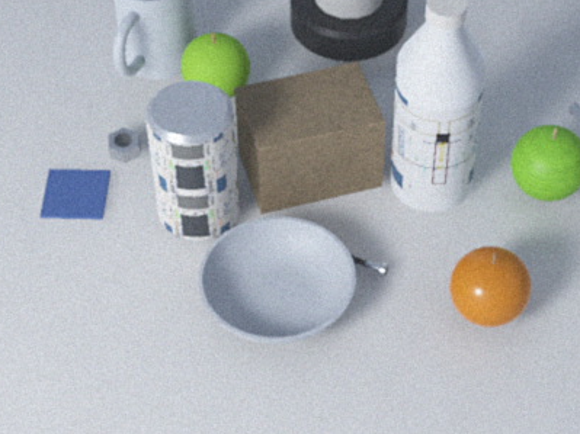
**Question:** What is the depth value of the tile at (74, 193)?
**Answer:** approximately 1.214 metres

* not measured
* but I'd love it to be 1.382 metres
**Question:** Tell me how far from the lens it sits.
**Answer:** approximately 1.214 metres

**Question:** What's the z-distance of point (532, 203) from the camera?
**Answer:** approximately 1.204 metres

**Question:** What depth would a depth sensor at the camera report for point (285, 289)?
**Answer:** approximately 1.146 metres

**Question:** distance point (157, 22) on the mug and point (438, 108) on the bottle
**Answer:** approximately 0.28 metres

